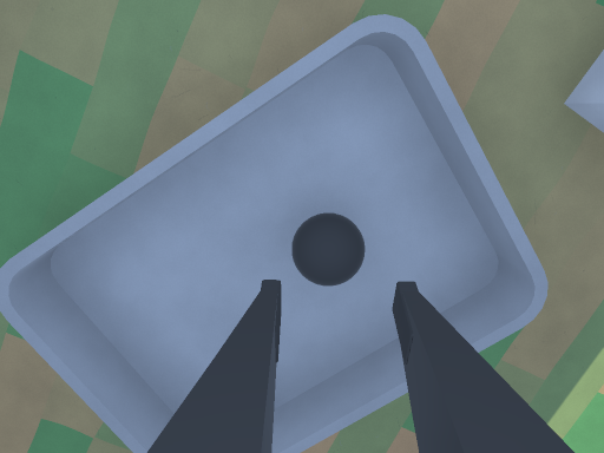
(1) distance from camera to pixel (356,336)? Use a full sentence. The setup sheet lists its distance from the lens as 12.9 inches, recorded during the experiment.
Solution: Along the camera's viewing axis, pixel (356,336) is 12.9 inches out.
